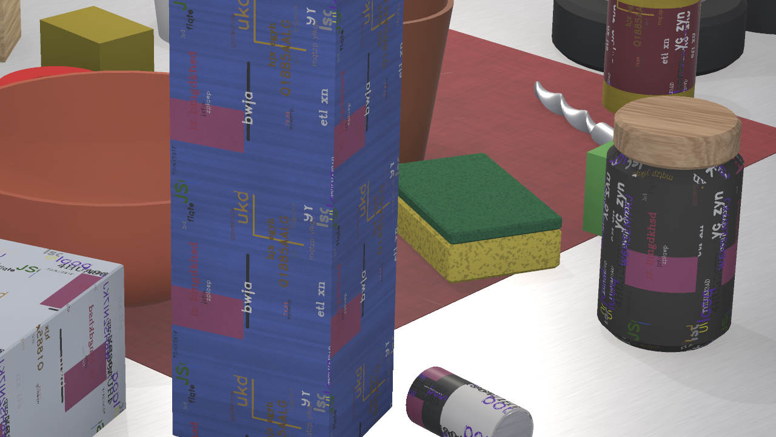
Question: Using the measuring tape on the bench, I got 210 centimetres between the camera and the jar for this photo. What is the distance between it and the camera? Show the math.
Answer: Depth = 210.0 cm (as stated)
So the depth is 210.0 cm.
